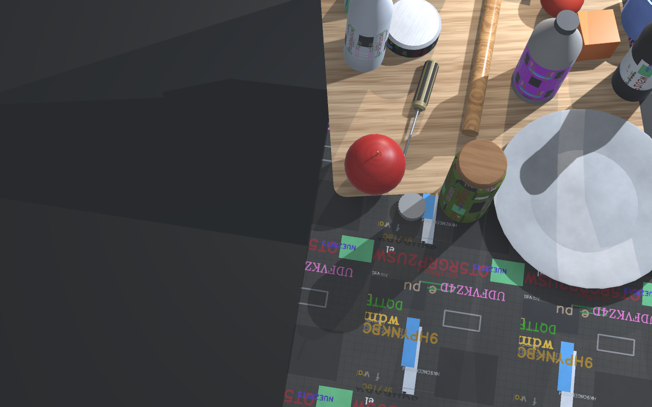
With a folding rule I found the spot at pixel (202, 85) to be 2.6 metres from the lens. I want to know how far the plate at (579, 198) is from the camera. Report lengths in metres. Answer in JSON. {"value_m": 1.7}
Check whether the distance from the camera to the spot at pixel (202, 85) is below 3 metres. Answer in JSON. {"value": true}
